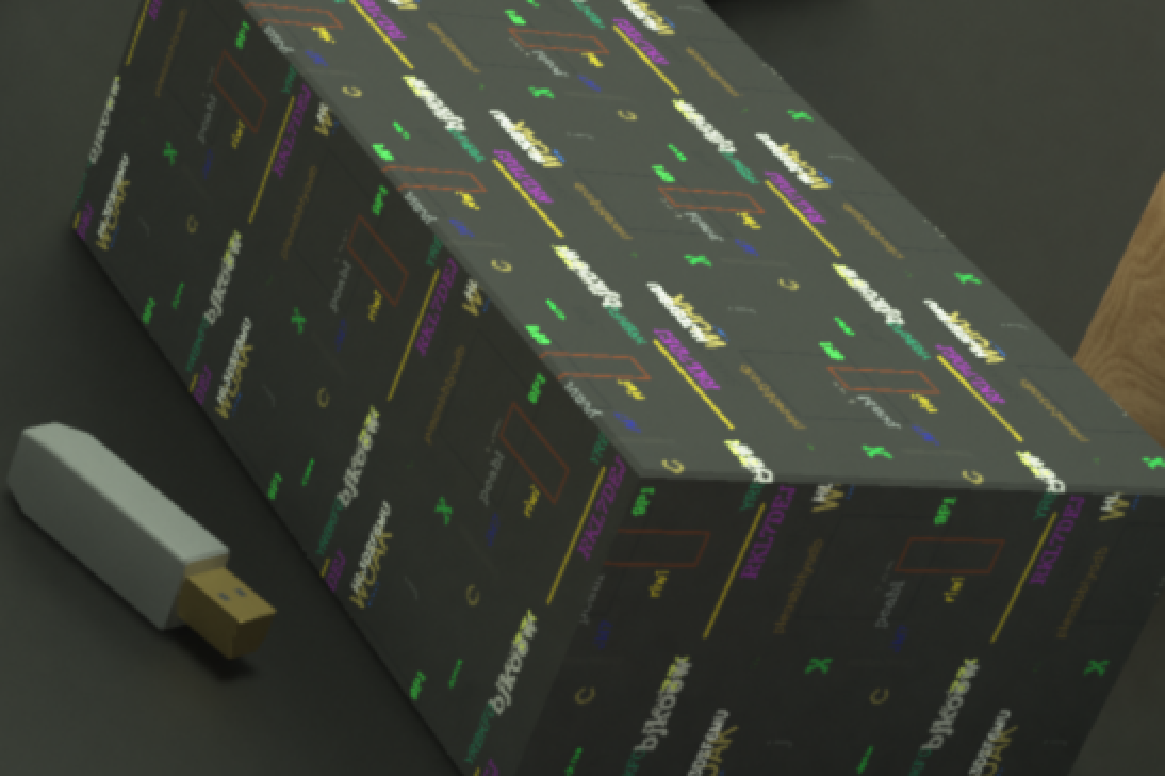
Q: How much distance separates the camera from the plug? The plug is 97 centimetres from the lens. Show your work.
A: Depth ≈ 97.0 cm (as stated)
Answer: 97.0 cm
